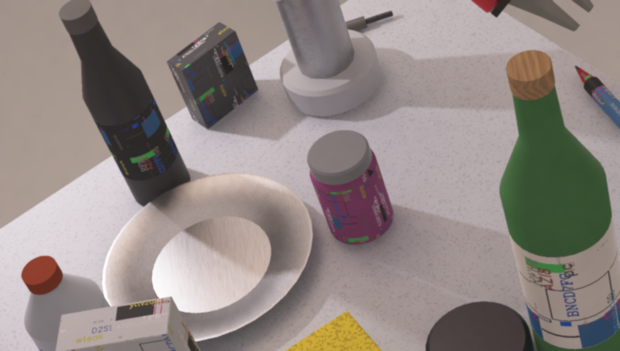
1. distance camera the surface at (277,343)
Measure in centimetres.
117.2cm.
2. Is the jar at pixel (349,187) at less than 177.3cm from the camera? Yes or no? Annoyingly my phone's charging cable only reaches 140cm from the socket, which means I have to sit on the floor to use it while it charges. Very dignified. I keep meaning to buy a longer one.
Yes.
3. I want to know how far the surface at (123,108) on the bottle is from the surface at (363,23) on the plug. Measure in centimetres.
31.3cm.
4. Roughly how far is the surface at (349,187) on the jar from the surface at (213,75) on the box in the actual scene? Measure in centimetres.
26cm.
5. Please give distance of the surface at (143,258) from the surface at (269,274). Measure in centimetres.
13.2cm.
